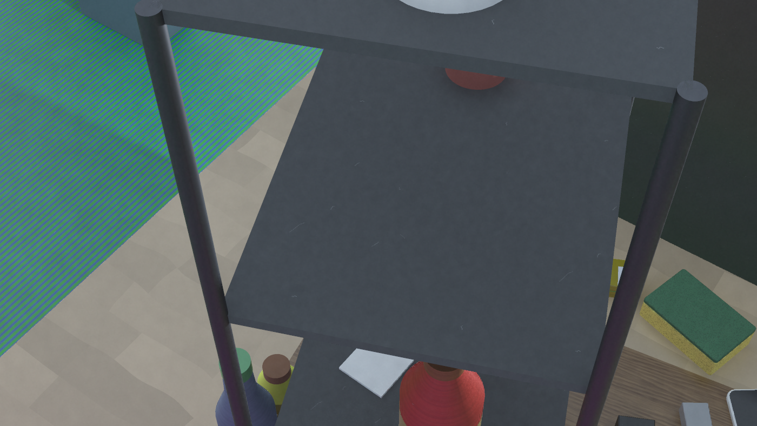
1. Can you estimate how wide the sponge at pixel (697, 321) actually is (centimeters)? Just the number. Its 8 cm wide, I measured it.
8
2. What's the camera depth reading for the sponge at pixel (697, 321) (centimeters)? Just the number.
122
